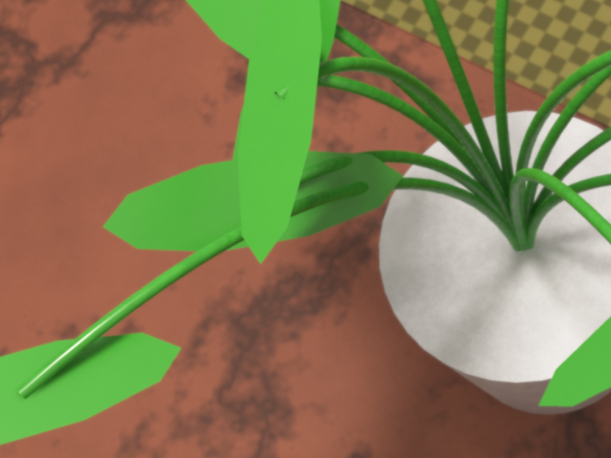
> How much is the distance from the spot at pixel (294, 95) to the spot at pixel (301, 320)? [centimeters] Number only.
32.2
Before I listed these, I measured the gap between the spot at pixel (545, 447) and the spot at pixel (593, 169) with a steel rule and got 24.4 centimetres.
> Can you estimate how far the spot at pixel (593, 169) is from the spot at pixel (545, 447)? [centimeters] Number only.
24.4
